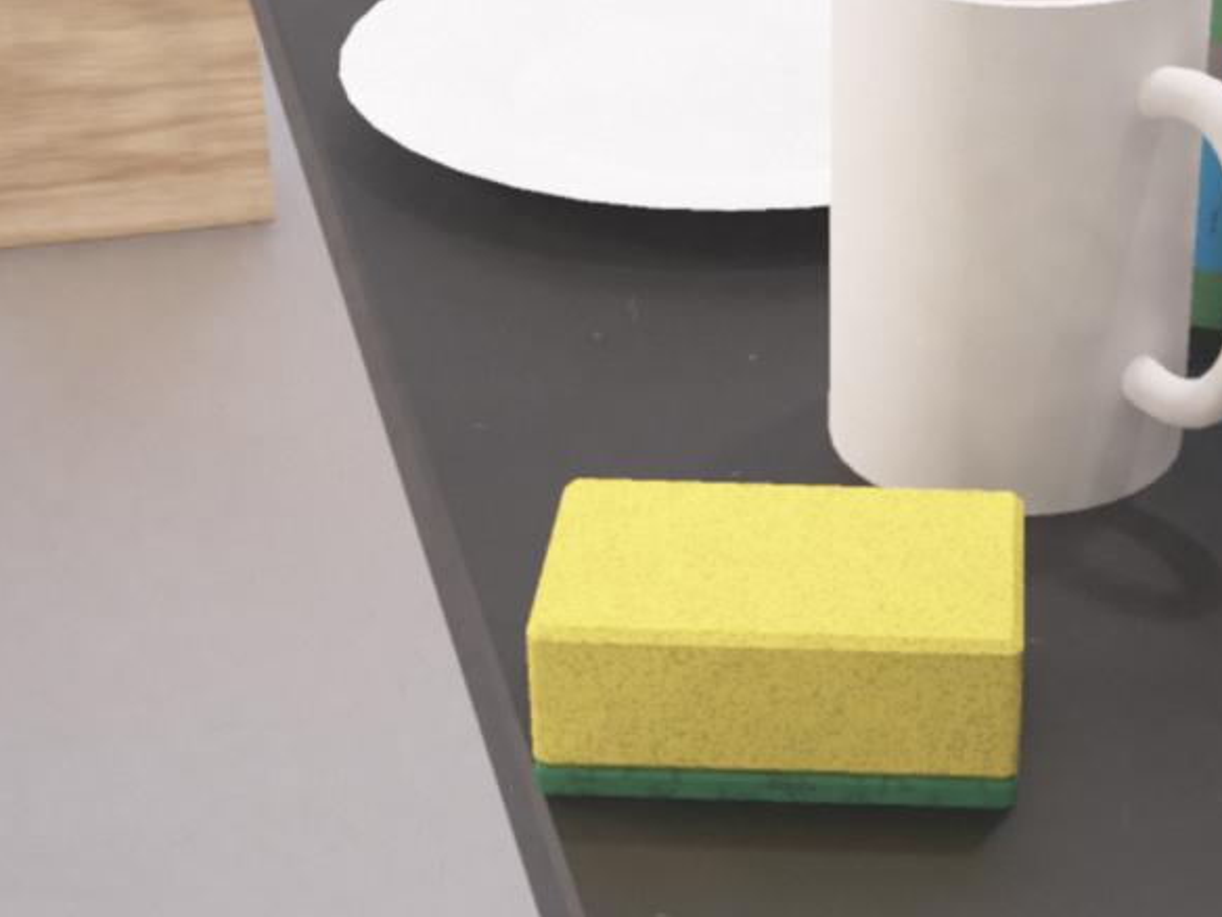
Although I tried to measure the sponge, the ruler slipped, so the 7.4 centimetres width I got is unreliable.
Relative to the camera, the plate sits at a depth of 86.4 centimetres.
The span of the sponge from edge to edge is 8.8 centimetres.
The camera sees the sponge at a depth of 54.7 centimetres.
